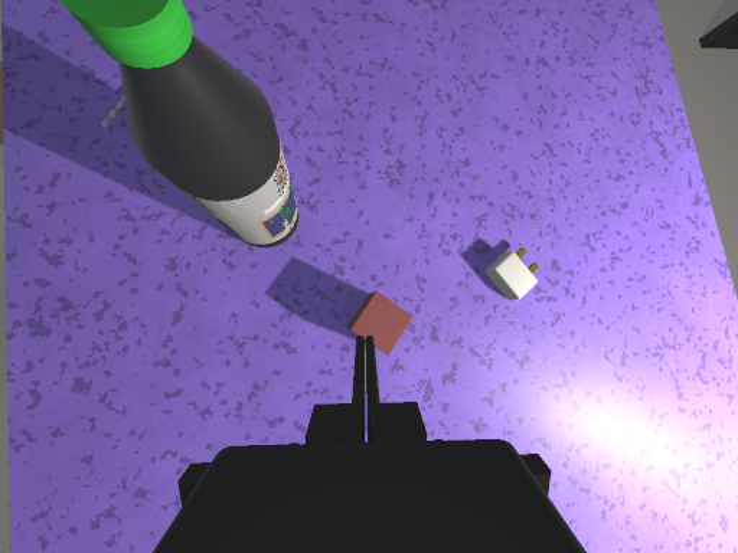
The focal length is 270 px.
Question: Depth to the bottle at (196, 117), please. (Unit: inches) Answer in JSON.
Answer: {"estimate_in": 4.3}

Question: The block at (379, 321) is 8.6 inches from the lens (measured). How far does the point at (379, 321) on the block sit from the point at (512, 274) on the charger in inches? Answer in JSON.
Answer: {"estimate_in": 5.7}

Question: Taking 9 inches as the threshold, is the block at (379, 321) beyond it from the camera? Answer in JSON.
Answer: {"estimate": false}

